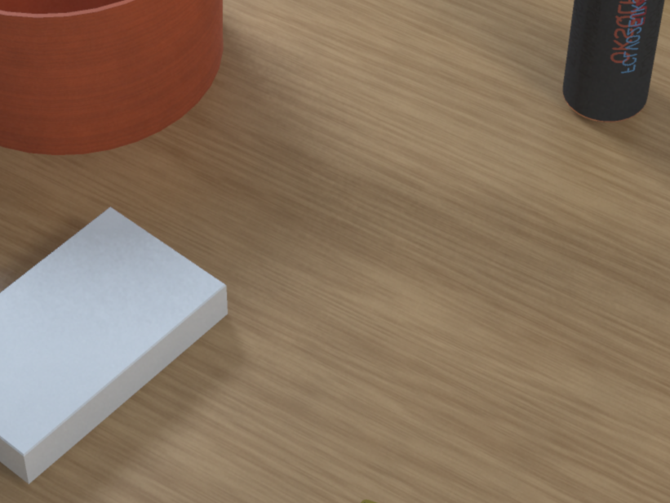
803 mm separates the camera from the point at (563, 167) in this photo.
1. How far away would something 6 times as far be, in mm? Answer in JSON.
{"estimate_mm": 4818}
